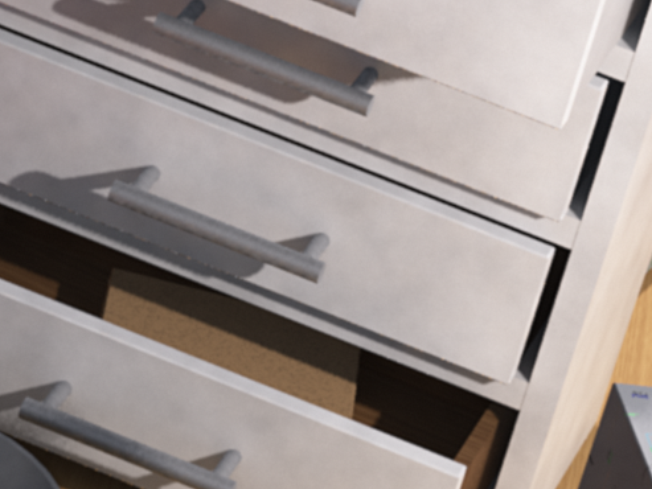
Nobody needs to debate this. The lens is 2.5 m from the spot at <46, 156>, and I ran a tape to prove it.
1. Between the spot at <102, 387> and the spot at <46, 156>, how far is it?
0.12 m
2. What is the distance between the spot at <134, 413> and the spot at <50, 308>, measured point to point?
0.07 m
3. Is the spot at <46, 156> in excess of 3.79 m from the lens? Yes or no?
No
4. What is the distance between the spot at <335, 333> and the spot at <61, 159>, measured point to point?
0.16 m
